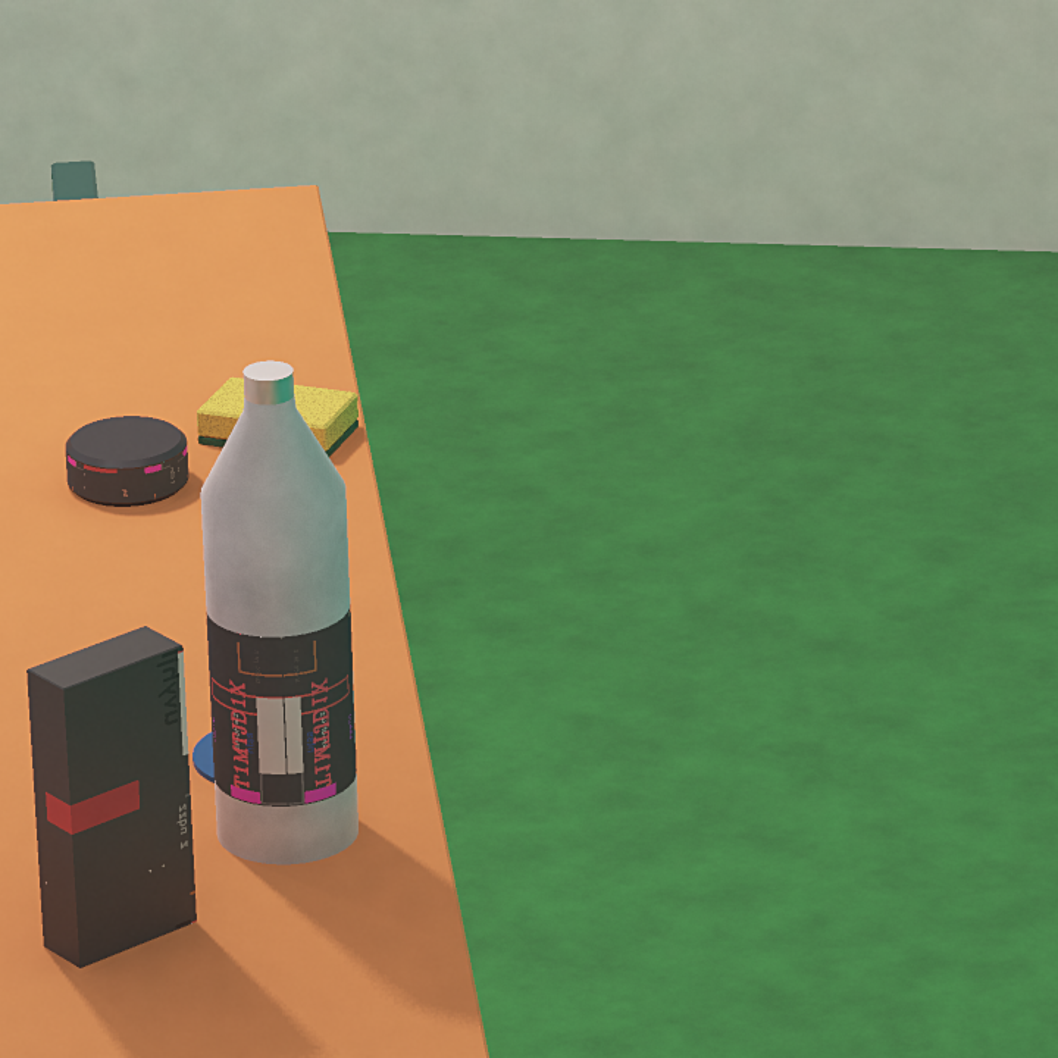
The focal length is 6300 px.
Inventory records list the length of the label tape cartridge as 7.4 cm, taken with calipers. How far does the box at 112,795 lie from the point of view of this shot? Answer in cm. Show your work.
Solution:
True size ~ 19.4 cm
Opposite edges: (103, 640), (122, 951)
Apparent size = sqrt((122 - 103)**2 + (951 - 640)**2) = 312 px
Depth = focal length * true size / apparent size = 6300 * 19.4 / 312 = 391.7 cm
